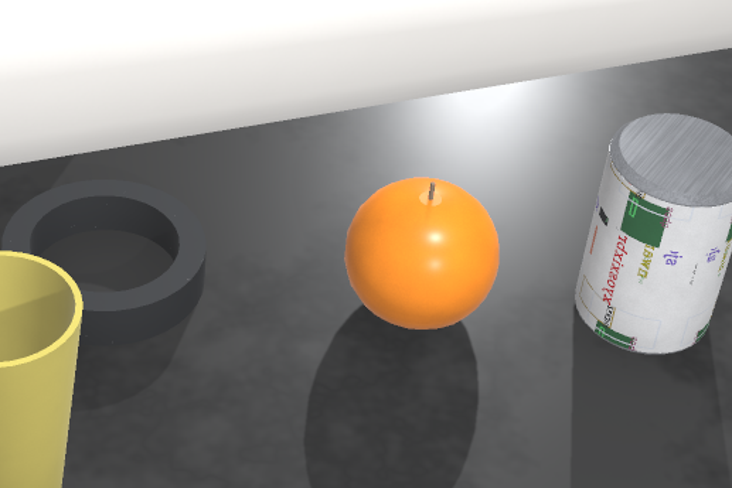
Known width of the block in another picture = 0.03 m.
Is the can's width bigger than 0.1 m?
No.
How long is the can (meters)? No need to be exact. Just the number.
0.13
